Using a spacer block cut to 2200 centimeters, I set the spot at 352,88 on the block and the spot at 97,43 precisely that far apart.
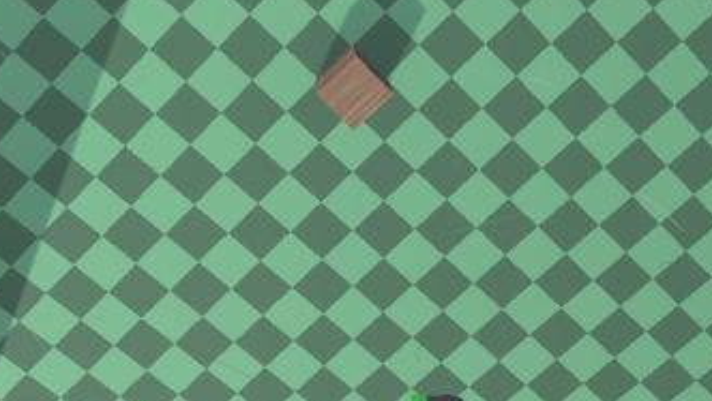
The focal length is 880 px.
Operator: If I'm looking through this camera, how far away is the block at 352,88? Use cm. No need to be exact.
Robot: 34 centimeters
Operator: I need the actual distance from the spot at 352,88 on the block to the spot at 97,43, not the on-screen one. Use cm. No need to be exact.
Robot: Roughly 10 centimeters. The 2200 centimeters figure must have the wrong number or unit.
